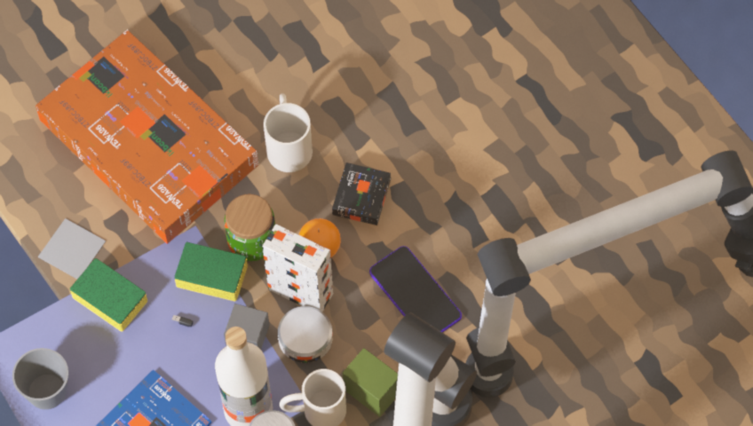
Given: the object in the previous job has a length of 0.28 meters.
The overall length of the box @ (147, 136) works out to 0.32 meters.
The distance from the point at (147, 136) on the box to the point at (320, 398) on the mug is 0.52 meters.
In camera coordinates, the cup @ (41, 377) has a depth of 3.83 meters.
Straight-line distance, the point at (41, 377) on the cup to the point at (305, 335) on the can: 0.42 meters.
